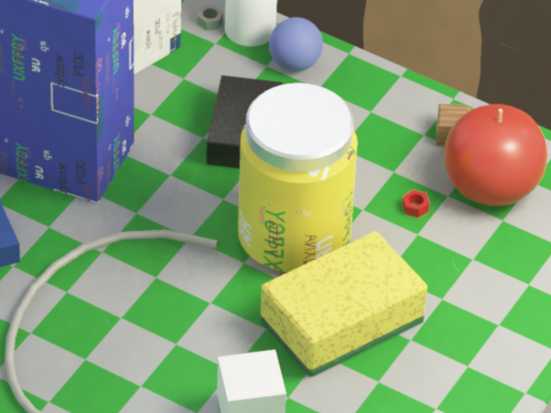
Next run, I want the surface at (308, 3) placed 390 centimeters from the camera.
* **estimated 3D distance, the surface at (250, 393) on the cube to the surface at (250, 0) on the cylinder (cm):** 35
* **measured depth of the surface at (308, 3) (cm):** 283
